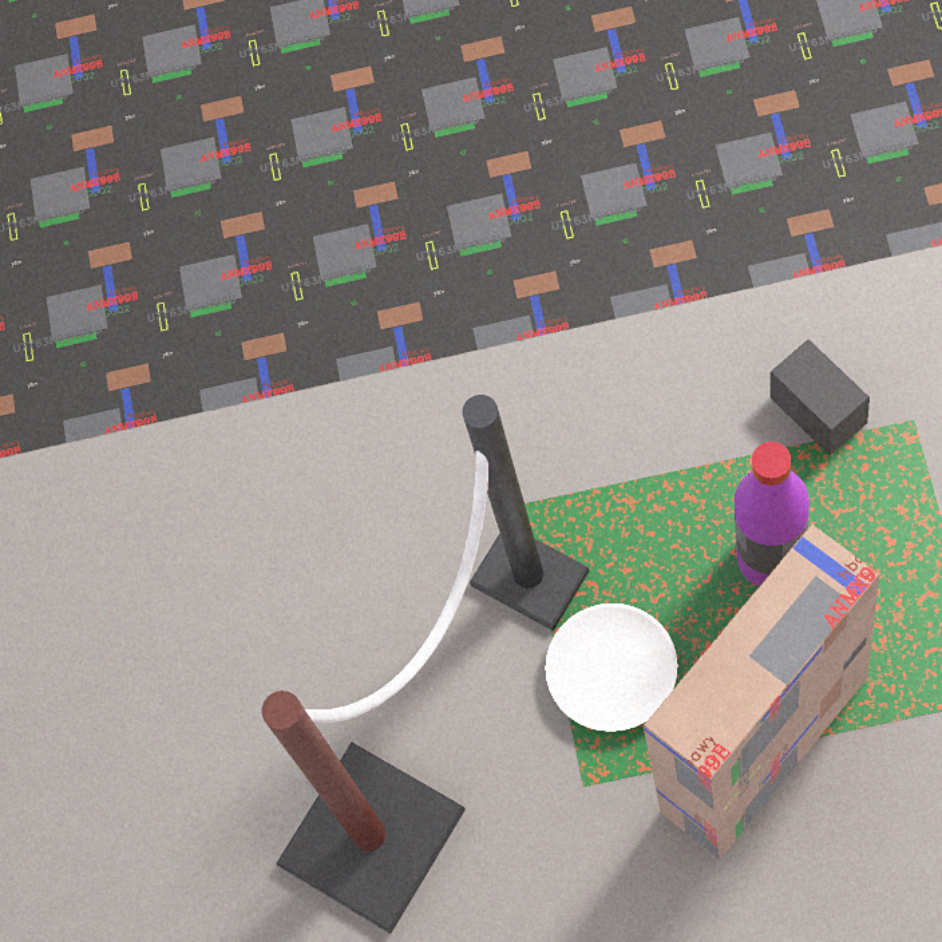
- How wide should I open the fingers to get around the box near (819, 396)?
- Probably around 0.06 metres.
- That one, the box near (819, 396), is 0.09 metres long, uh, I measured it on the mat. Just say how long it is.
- It's 0.09 metres long.
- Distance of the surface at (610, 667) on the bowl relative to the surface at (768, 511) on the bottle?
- It comes to 0.23 metres.
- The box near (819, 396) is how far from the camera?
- That's 2.14 metres.
